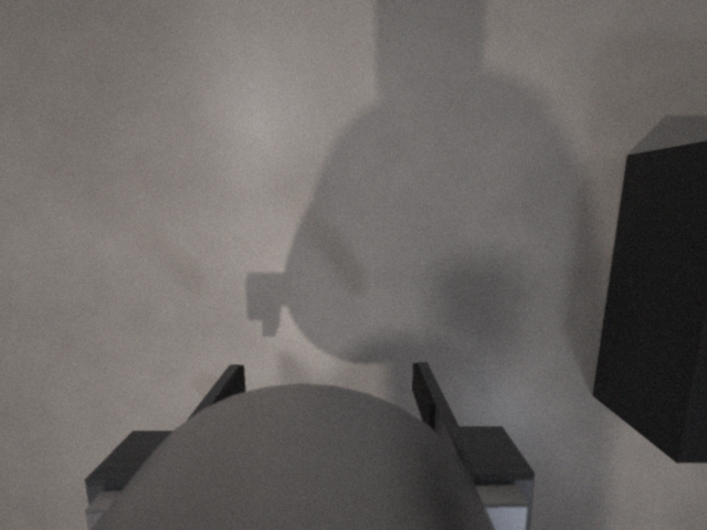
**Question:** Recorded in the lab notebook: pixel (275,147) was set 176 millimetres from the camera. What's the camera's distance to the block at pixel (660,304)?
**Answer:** 156 millimetres.

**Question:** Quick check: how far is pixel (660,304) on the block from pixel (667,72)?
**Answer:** 115 millimetres.

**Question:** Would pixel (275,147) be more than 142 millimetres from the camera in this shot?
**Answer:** Yes.

